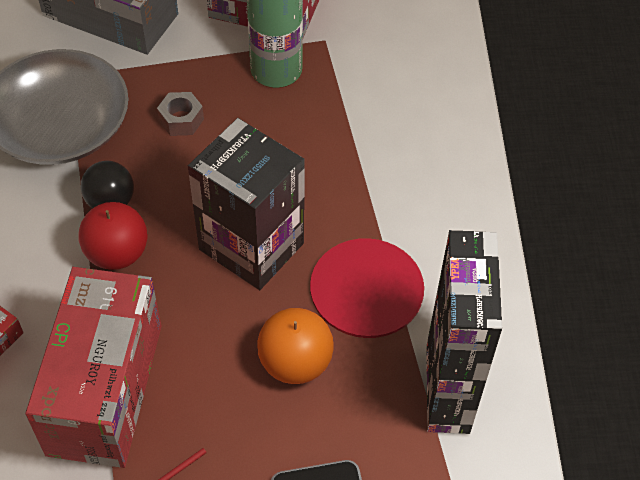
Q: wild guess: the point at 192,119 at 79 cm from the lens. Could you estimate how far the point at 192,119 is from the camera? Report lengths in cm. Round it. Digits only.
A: 109
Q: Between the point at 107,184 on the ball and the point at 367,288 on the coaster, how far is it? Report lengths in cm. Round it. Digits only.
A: 25
